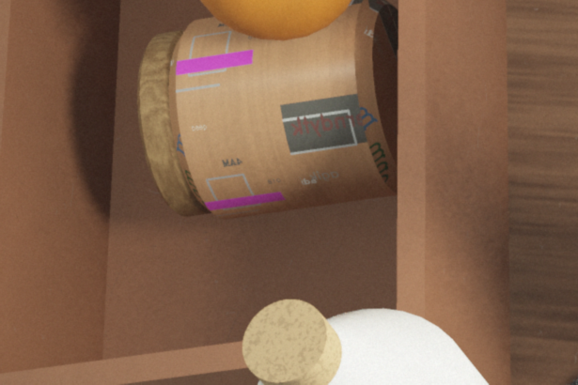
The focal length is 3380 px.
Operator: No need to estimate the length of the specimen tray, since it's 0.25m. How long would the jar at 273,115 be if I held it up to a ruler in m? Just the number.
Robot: 0.11
